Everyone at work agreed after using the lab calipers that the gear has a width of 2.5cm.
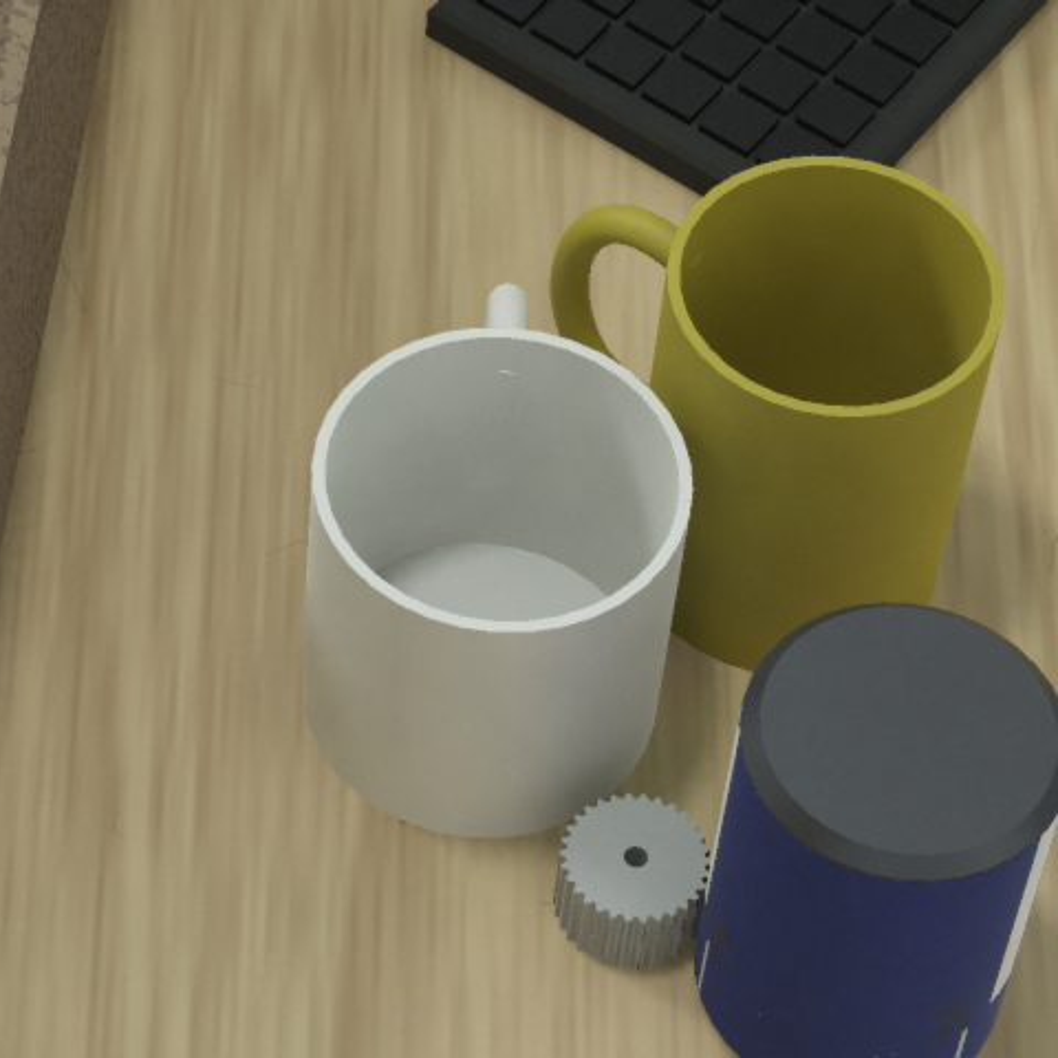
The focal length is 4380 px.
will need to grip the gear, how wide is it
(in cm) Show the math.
Actual size: about 2.5 cm (given)
So the width is 2.5 cm.
